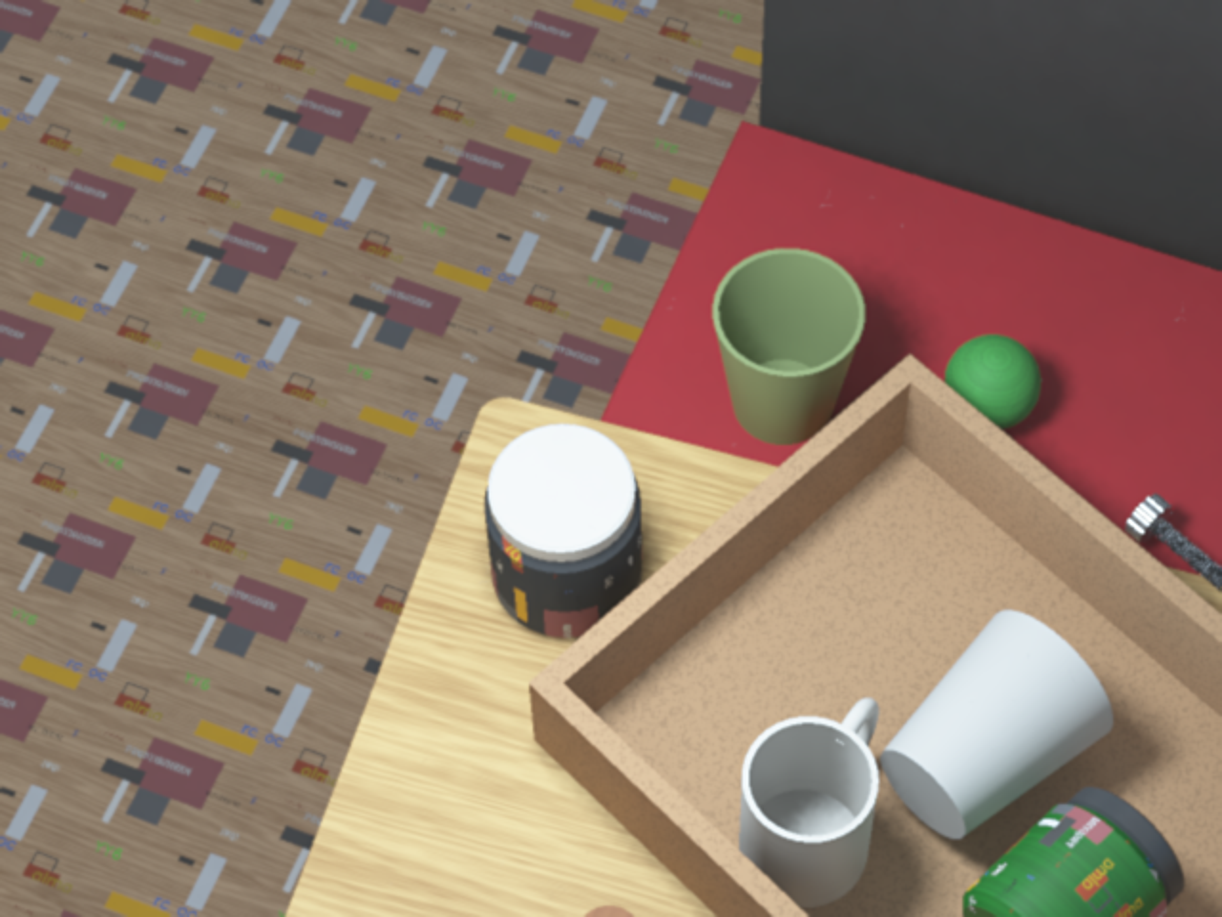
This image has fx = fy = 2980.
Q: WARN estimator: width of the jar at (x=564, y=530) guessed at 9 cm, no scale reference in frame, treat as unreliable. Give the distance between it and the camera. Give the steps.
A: Physical span ≈ 8.4 cm
Endpoints: (488, 533), (641, 528)
Span in the image = √((641 - 488)² + (533 - 528)²) = 153 px
Depth = focal length × physical span / span in the image = 2980 × 8.4 / 153 = 163.6 cm
